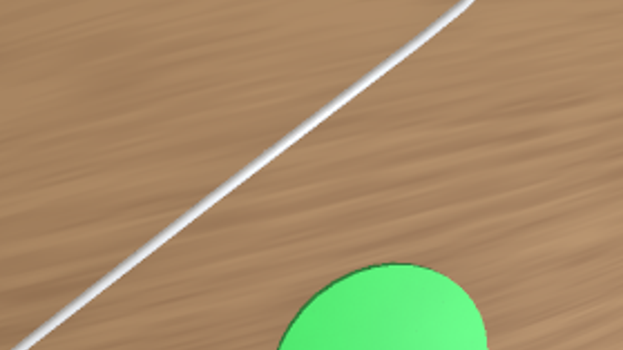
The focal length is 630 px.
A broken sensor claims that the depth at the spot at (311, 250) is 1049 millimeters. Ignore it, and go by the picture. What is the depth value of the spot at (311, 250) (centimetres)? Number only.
23.4
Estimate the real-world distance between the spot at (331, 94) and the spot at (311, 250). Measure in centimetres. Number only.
5.8
